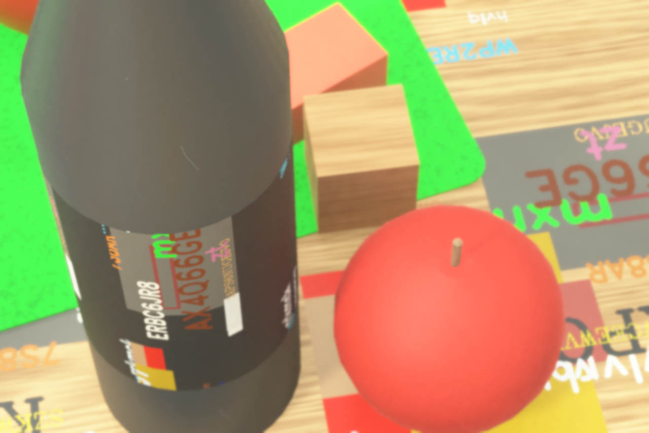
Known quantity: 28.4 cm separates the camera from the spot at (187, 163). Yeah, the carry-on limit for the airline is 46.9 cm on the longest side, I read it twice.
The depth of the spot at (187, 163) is 28.4 cm.
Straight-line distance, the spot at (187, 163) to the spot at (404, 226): 9.2 cm.
